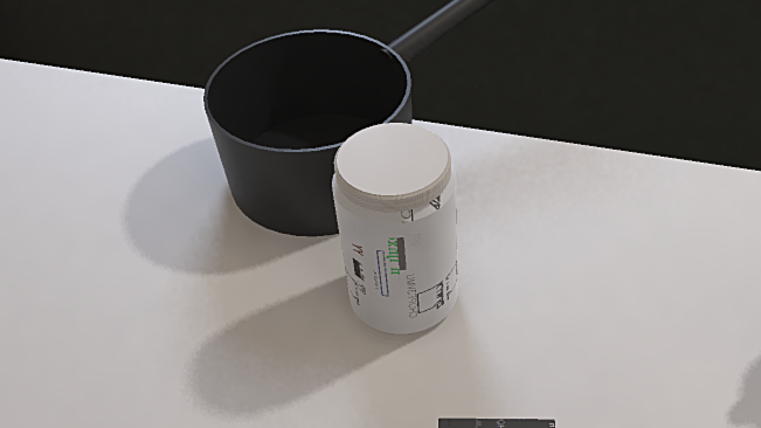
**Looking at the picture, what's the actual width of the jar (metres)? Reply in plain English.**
Roughly 0.08 m.

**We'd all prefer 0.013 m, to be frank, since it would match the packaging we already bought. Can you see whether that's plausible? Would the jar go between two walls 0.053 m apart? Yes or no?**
no

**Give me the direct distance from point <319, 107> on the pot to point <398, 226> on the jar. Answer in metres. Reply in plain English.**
roughly 0.304 m

